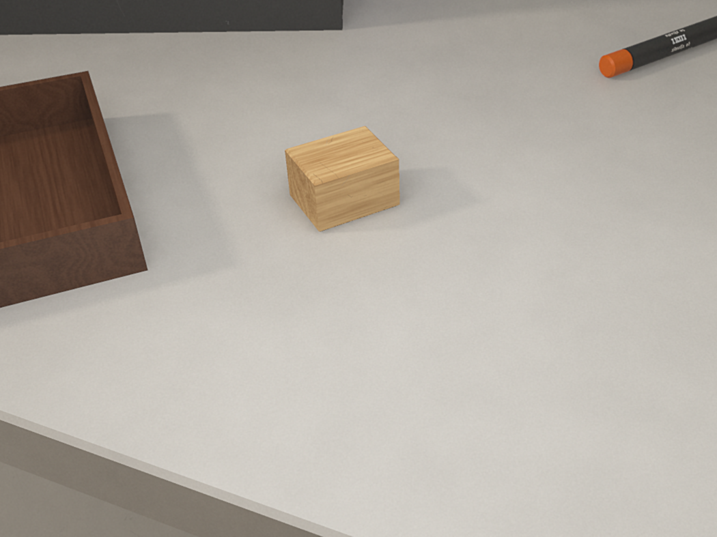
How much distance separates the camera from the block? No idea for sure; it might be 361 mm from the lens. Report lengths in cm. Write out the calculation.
True size: about 4.7 cm
Edge pixels: (289, 194), (398, 162)
Apparent size = sqrt((398 - 289)^2 + (194 - 162)^2) = 114 px
Focal length: about 890 px
Distance = focal length * true size / apparent size = 890 * 4.7 / 114 = 36.7 cm
